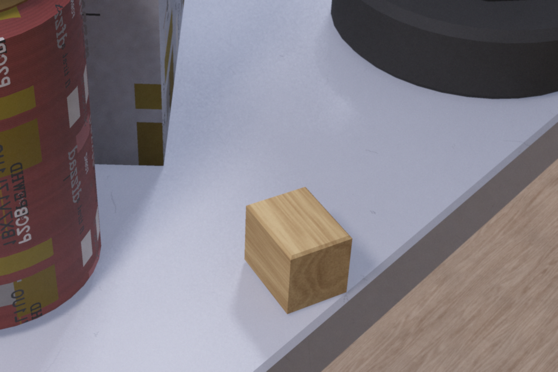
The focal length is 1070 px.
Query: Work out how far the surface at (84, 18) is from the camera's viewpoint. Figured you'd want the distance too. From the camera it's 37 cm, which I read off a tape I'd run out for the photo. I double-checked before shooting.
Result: 37 cm.
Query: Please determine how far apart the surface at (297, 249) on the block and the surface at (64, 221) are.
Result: 7 cm.
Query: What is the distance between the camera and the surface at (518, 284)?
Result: 166 cm.
